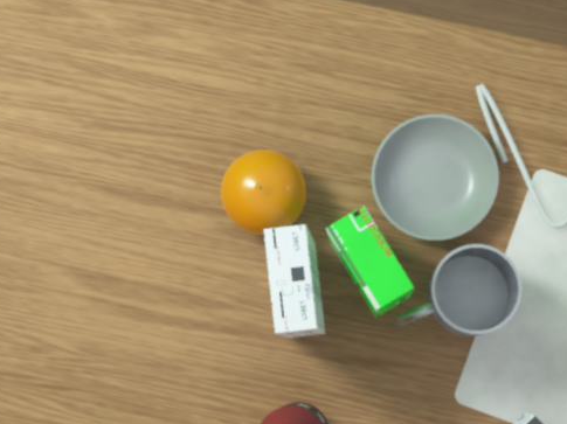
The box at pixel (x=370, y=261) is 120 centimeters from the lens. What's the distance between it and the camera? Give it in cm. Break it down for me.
Distance from the camera = 120.0 cm (as stated)
Answer: 120.0 cm
